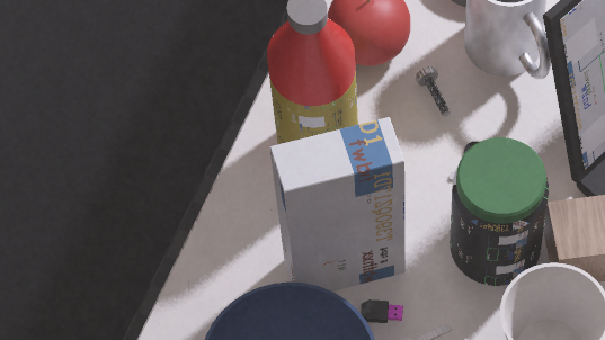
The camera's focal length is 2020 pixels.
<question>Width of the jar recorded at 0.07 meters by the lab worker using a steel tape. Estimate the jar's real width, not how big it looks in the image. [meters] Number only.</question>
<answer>0.07</answer>
